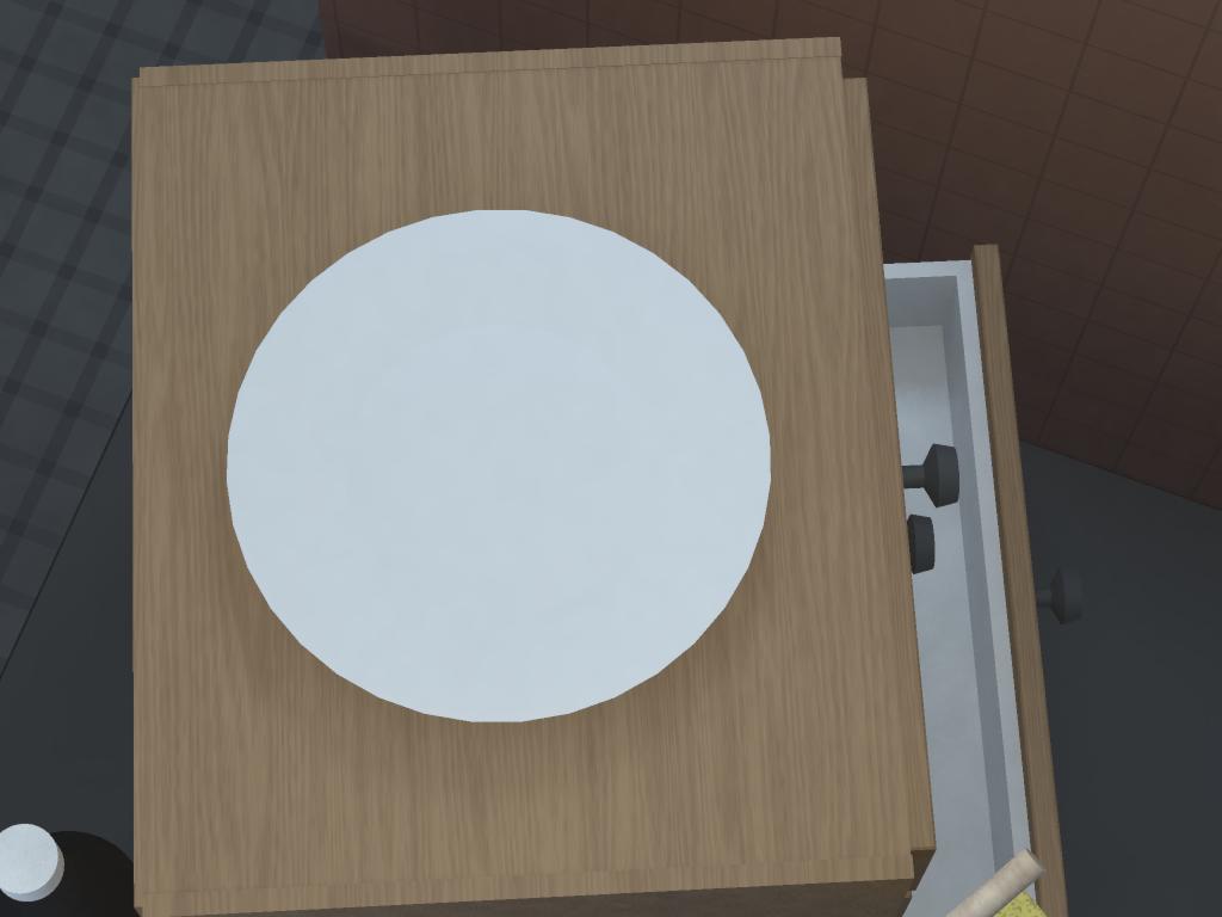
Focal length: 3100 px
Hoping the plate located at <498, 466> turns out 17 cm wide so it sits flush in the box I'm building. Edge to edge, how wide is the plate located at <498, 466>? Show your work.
Distance from the camera ~ 126.2 cm
Endpoints: (227, 466), (770, 466)
Size in pixels = 770 - 227 = 543 px
Real size = distance from the camera * size in pixels / focal length = 126.2 * 543 / 3100 = 22.1 cm
